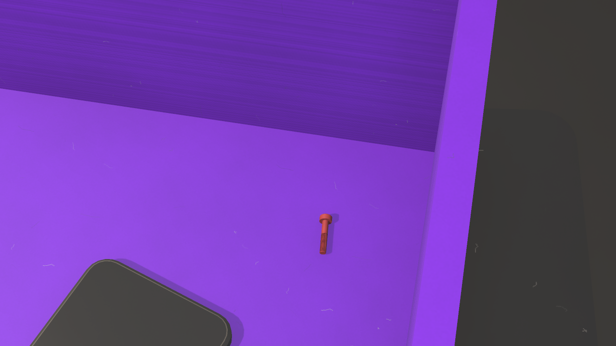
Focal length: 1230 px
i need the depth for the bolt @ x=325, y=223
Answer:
551 mm.
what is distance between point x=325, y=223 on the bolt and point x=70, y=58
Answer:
Straight line: 141 mm.
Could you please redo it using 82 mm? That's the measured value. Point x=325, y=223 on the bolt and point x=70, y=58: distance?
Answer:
You said it's 82 mm.
